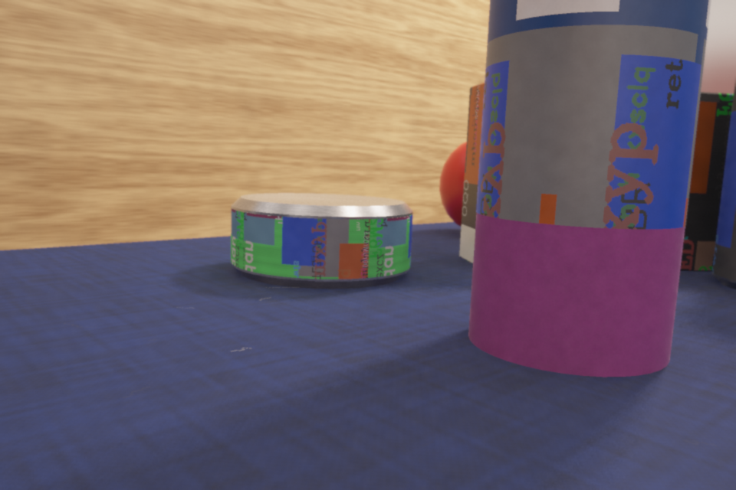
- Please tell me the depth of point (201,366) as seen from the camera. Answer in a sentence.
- Relative to the camera, point (201,366) sits at a depth of 0.162 m.
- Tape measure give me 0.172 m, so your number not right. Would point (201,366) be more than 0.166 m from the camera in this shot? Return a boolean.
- True
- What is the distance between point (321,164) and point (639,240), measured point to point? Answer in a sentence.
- In the real scene, point (321,164) and point (639,240) are separated by 0.766 m, point to point.
